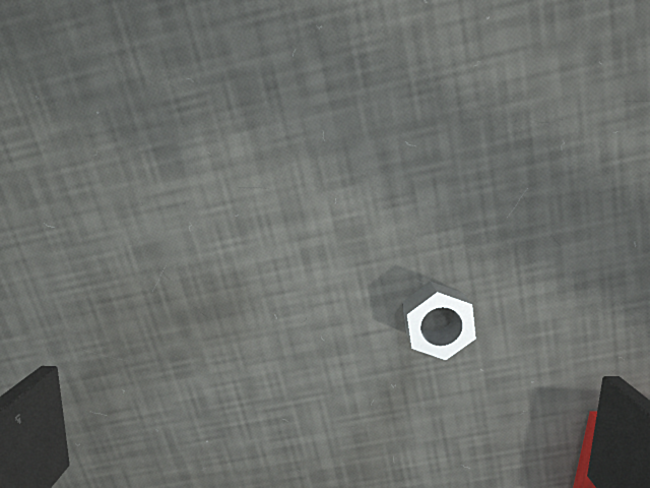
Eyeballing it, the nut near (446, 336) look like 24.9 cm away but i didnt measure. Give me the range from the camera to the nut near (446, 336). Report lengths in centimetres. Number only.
18.3

